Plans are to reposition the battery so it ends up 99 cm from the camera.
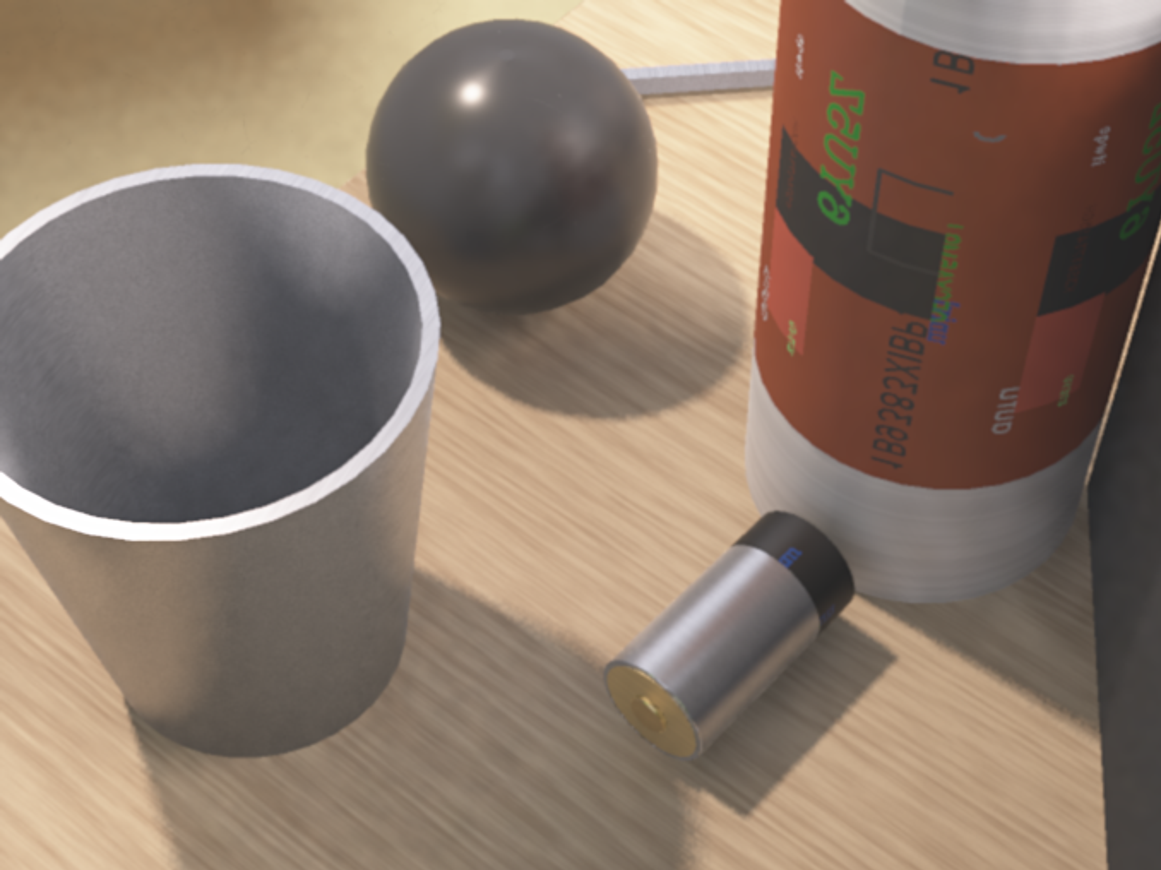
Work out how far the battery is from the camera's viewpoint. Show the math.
True span ≈ 5.5 cm
Opposite edges: (634, 729), (826, 537)
Span in the image = √((826 − 634)² + (729 − 537)²) = 272 px
Focal length ≈ 2090 px
Depth = focal length × true span / span in the image = 2090 × 5.5 / 272 = 42.3 cm
